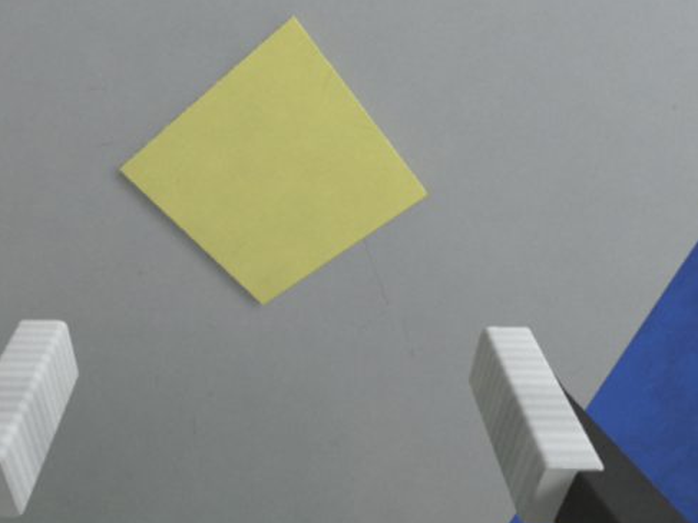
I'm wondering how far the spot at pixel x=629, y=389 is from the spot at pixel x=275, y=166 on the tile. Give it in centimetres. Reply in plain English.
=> The Euclidean distance from the spot at pixel x=275, y=166 on the tile to the spot at pixel x=629, y=389 measures 128.6 cm.
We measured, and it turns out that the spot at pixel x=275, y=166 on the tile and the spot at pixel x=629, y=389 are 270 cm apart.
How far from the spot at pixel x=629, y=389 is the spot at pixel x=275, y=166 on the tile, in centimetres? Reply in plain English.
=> Taking depth into account, the spot at pixel x=275, y=166 on the tile and the spot at pixel x=629, y=389 are 270 cm apart.
